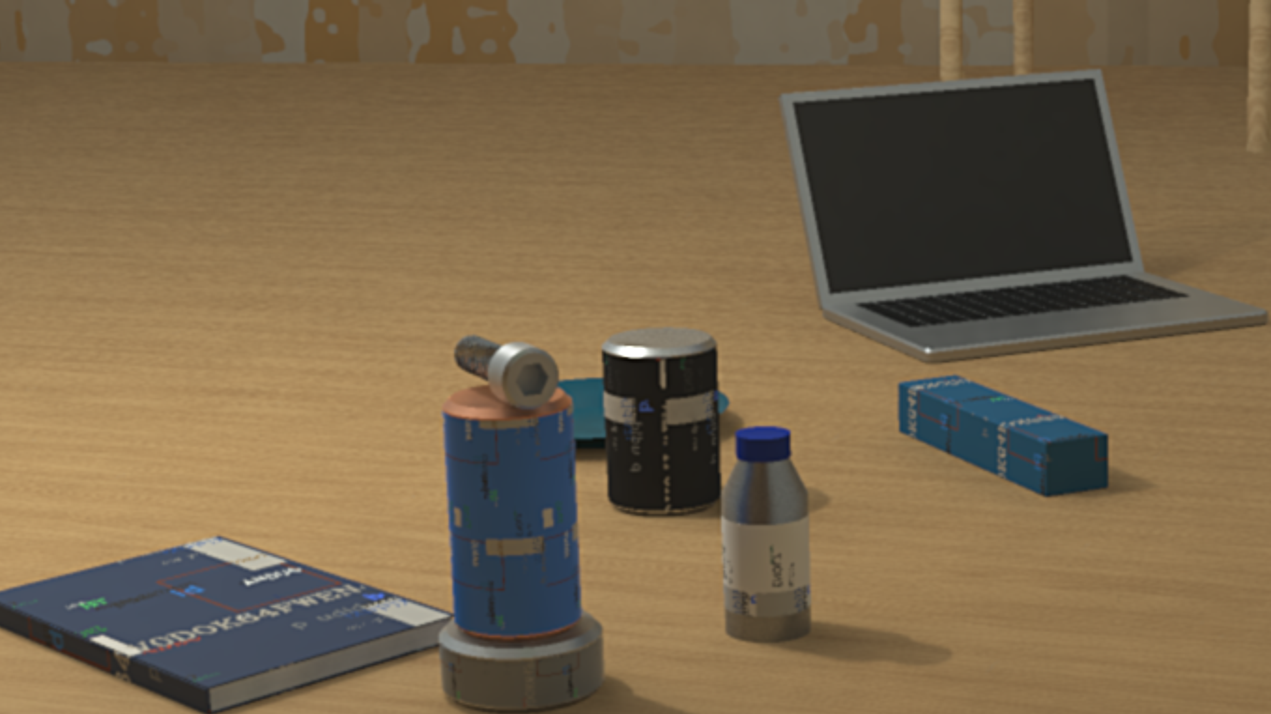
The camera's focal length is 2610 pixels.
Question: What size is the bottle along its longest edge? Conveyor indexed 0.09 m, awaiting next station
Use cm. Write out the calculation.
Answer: Distance ≈ 141.1 cm
Edges: (763, 426), (768, 641)
Size in the image = sqrt((768 - 763)^2 + (641 - 426)^2) = 215 px
True size = distance * size in the image / focal length = 141.1 * 215 / 2610 = 11.6 cm
